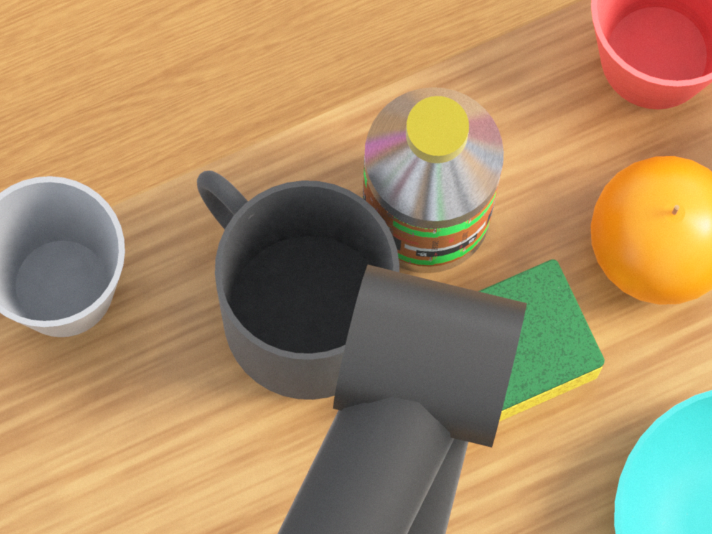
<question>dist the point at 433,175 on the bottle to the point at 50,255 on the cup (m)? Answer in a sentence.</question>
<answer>They're about 0.24 meters apart.</answer>
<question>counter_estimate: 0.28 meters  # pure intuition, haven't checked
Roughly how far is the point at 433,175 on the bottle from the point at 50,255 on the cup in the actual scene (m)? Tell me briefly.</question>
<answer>About 0.24 meters, straight-line.</answer>
